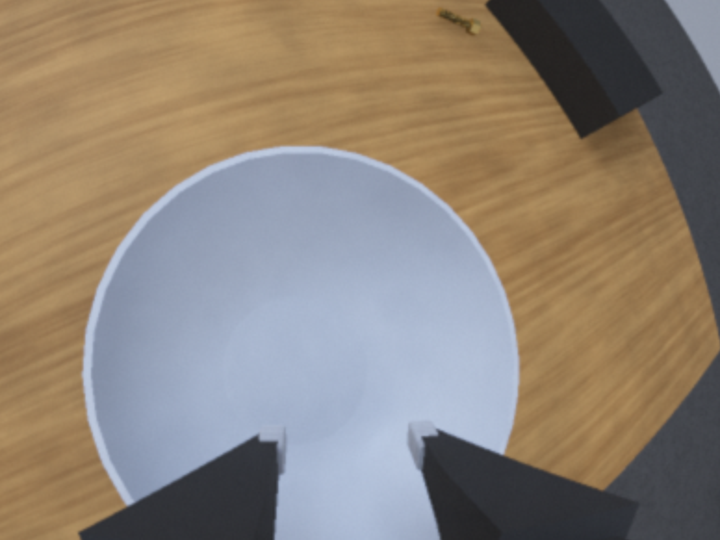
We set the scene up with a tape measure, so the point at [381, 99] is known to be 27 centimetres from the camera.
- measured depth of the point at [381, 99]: 27 centimetres.
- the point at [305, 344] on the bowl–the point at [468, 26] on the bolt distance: 27.8 centimetres.
